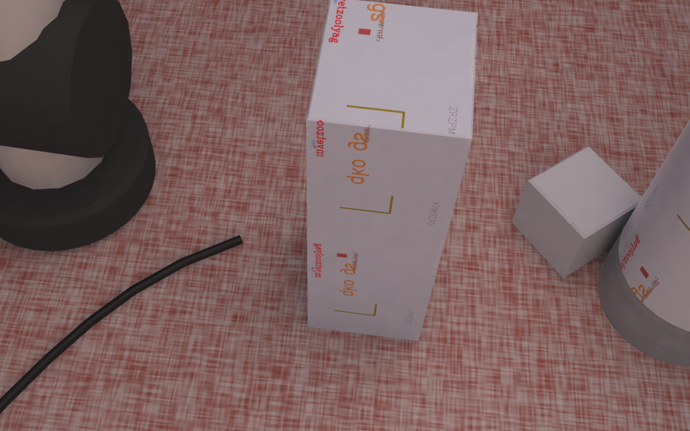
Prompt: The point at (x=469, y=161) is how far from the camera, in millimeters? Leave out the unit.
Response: 538

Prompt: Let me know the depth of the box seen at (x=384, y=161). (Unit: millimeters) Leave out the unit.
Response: 327

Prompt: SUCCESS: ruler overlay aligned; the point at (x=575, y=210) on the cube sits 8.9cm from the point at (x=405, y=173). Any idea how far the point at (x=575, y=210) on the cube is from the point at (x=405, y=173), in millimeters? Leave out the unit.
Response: 89

